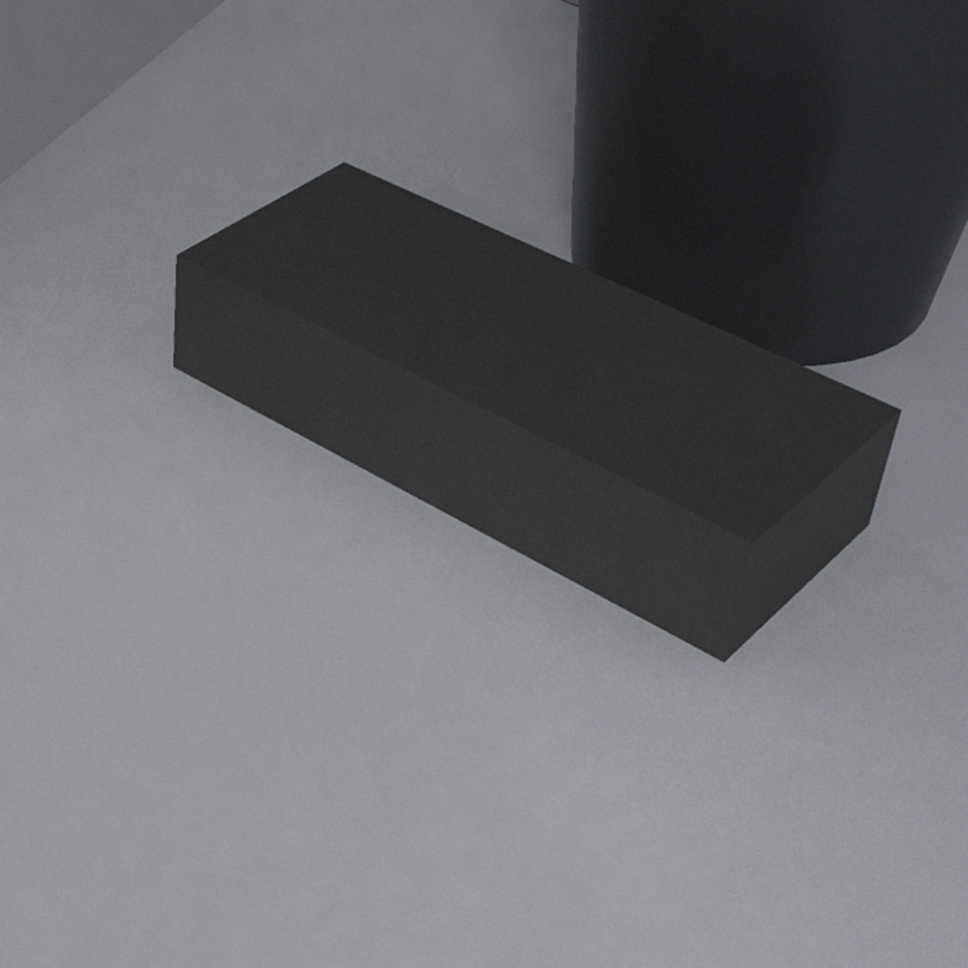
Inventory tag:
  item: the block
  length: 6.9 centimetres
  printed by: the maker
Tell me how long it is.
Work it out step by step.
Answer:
True size = 6.9 cm (from the question)
So the length is 6.9 cm.
